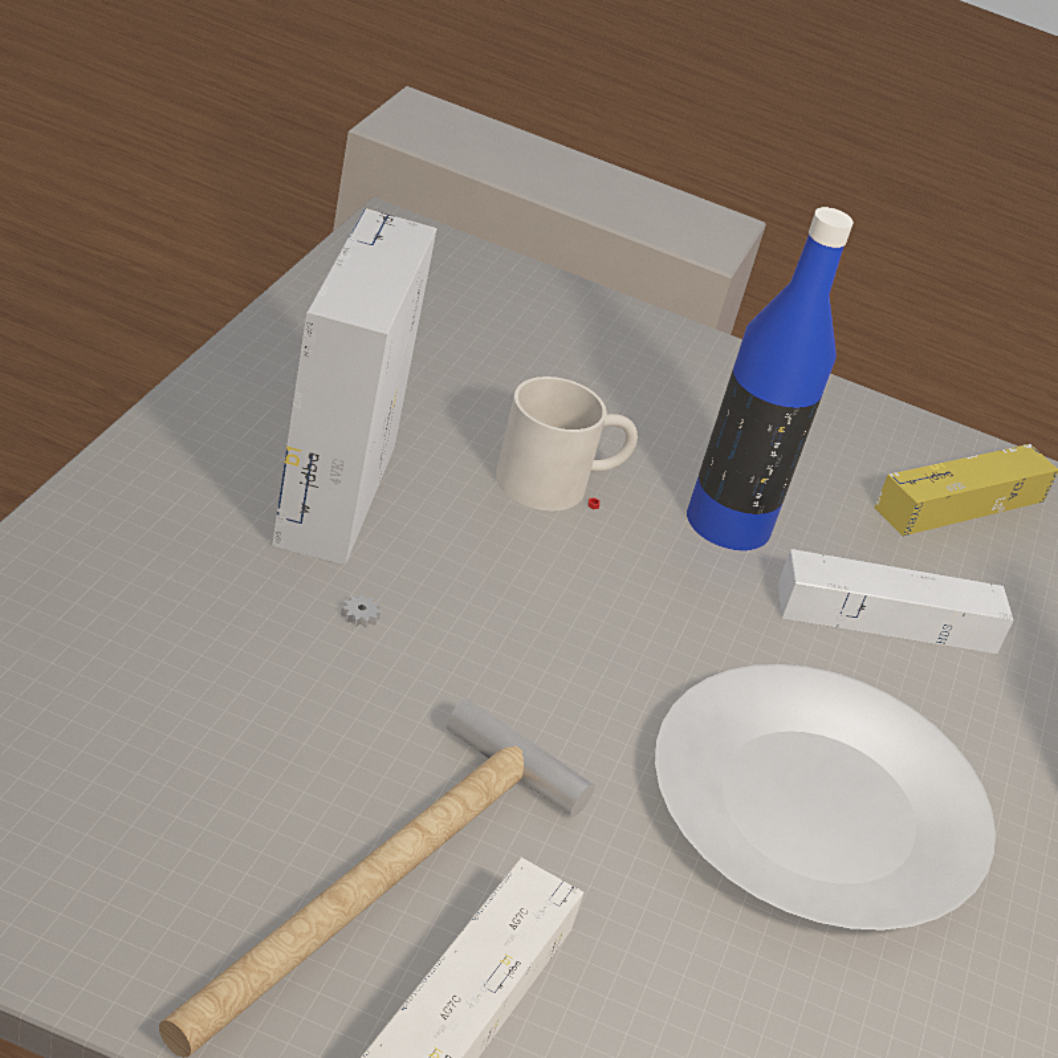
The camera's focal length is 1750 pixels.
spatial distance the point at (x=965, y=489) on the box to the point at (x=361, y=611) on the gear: 0.57 m
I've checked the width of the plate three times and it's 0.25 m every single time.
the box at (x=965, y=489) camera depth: 1.57 m
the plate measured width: 0.25 m
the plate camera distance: 1.26 m
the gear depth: 1.28 m
